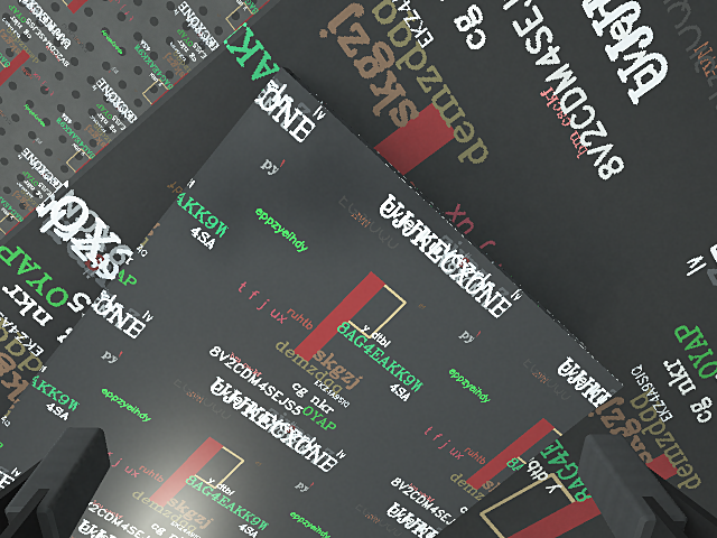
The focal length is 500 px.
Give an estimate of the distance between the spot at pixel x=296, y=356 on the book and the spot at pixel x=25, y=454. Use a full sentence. Between the spot at pixel x=296, y=356 on the book and the spot at pixel x=25, y=454, the distance is 9 cm.
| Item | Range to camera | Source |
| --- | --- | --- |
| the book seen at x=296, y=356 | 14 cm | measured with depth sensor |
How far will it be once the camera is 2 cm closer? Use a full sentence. Going by the figure you gave, it's 12 cm.
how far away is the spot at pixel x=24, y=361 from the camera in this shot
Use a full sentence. The spot at pixel x=24, y=361 is at a depth of 16 cm.
